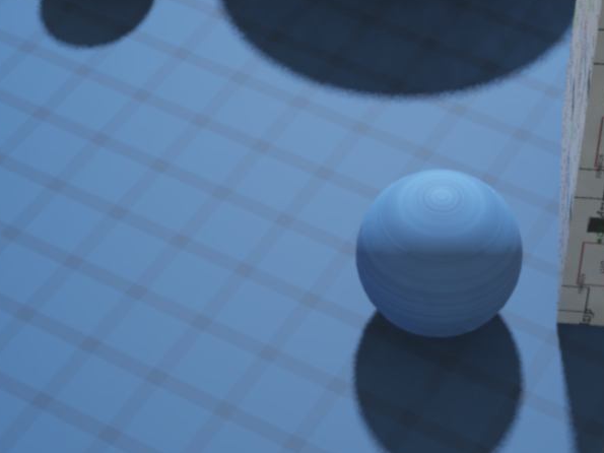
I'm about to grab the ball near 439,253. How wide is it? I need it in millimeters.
51 millimeters.
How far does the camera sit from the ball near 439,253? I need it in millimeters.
506 millimeters.
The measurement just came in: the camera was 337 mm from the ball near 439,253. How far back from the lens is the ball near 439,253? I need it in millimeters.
337 millimeters.
